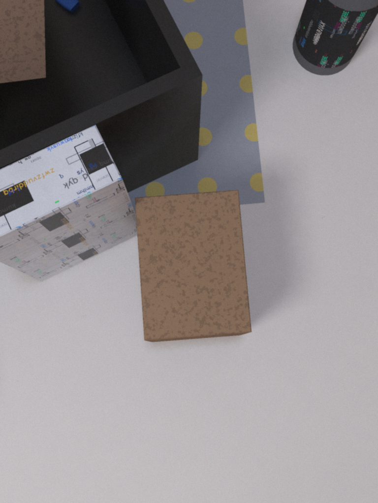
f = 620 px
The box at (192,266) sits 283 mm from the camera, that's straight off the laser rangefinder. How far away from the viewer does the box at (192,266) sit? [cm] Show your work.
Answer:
Depth ≈ 28.3 cm (as stated)
No estimate is needed, so the answer is 28.3 cm.
